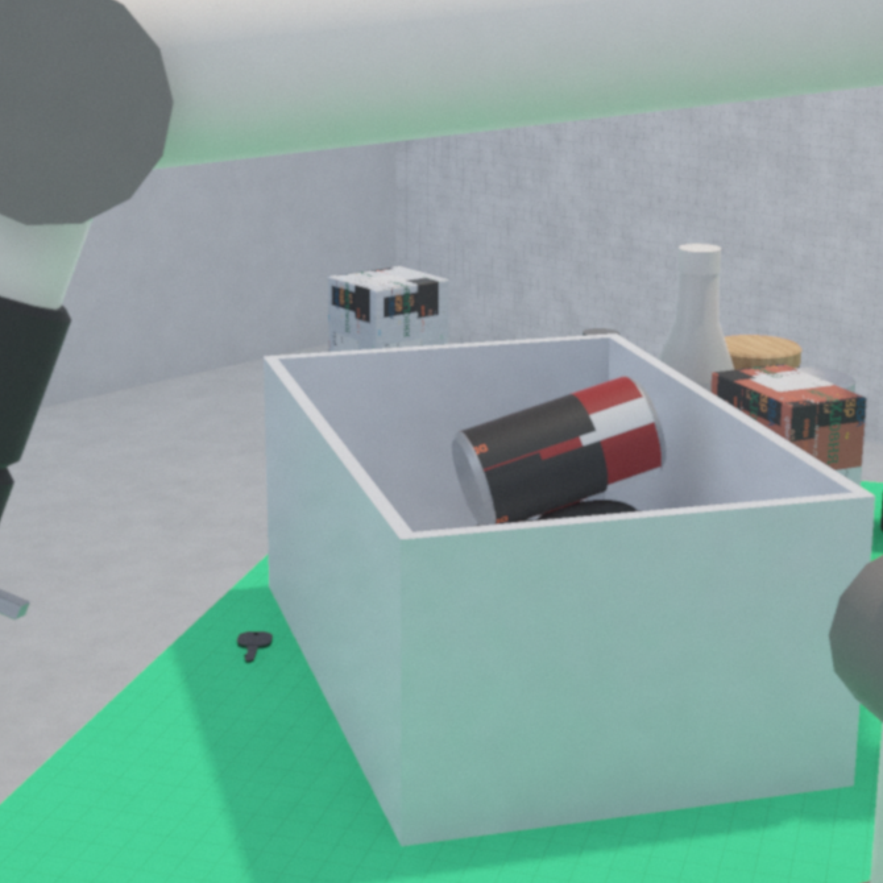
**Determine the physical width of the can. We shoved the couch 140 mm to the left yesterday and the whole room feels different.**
64 mm

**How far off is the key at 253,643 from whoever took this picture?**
1185 mm

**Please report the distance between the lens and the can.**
1103 mm

